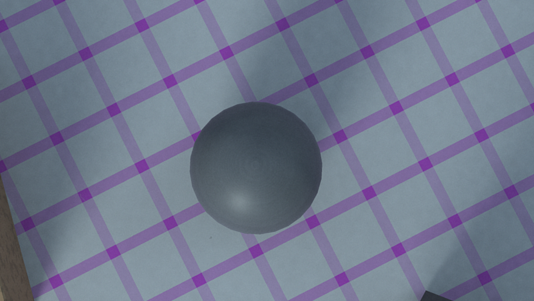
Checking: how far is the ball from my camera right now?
43.6 cm
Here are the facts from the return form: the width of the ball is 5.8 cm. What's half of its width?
2.9 cm
